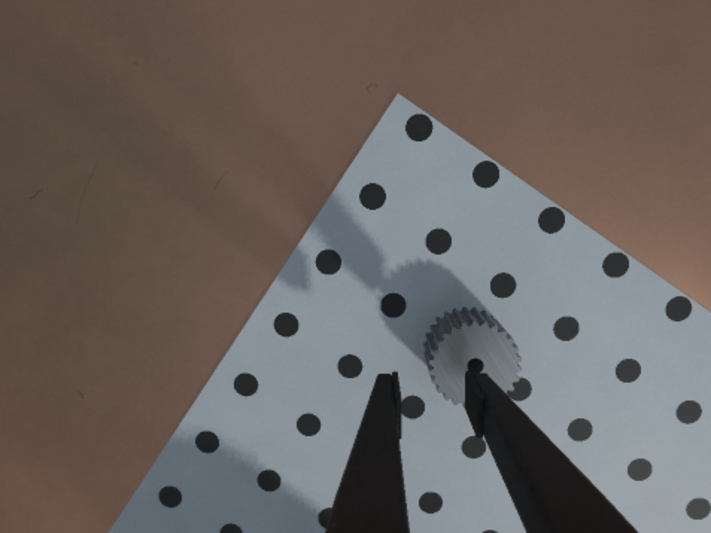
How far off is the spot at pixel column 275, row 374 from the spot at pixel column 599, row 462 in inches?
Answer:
4.9
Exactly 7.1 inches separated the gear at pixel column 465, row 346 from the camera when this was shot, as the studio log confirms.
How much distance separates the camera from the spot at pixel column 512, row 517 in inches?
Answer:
8.4
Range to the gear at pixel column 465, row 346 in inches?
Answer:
7.1
